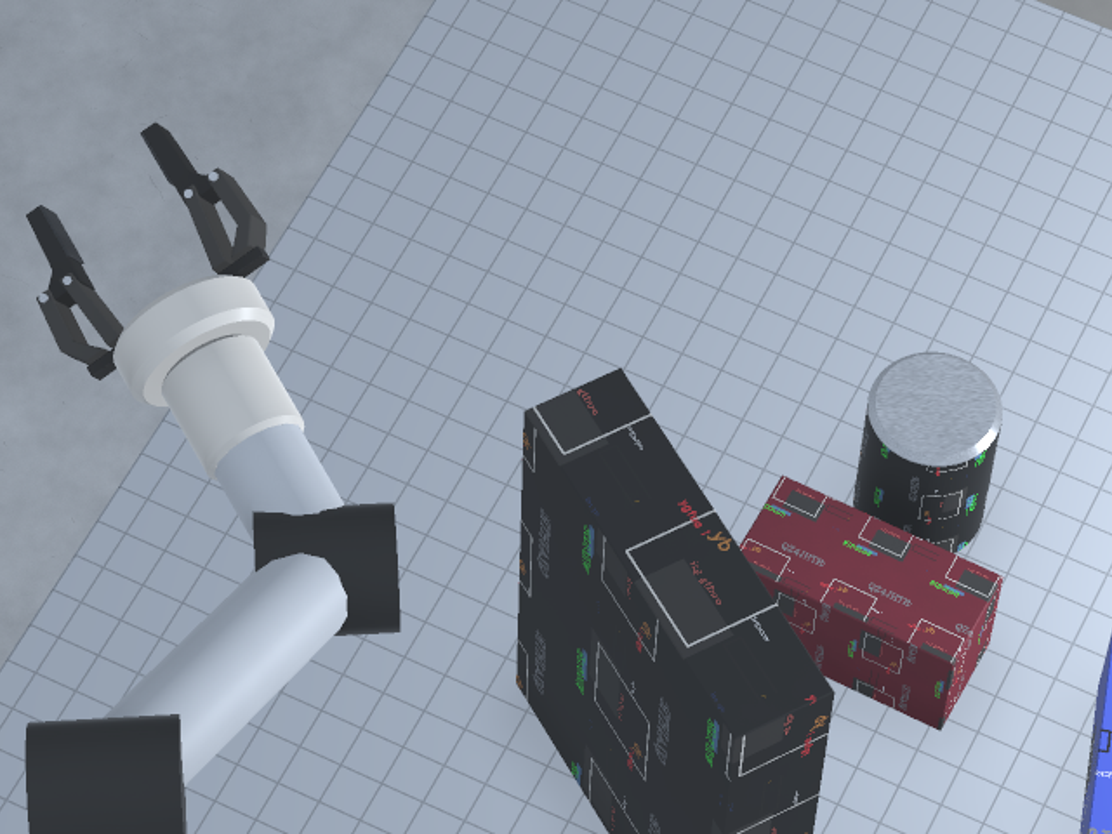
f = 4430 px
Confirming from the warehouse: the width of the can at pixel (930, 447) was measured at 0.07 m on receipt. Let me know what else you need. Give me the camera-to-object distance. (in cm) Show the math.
Real size: about 7.0 cm, as given
Edges: (864, 436), (993, 462)
Size in the image = sqrt((993 - 864)^2 + (462 - 436)^2) = 132 px
Distance = focal length * real size / size in the image = 4430 * 7.0 / 132 = 234.9 cm
